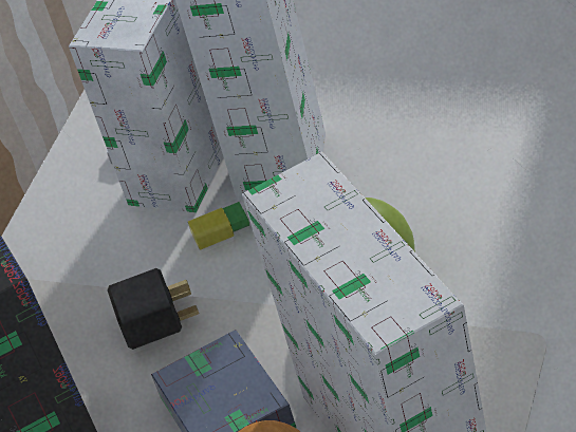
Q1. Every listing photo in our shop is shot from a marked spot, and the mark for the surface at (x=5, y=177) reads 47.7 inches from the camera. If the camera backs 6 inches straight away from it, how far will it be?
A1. 53.7 inches

